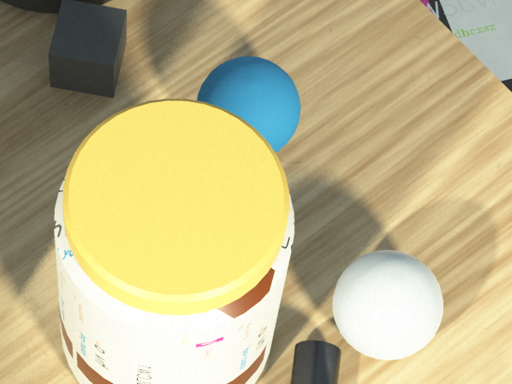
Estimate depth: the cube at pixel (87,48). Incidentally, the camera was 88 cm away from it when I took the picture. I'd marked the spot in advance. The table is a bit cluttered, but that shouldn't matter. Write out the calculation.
Distance from the camera ≈ 88.0 cm (as stated)
There's nothing to calculate: the depth is 88.0 cm.
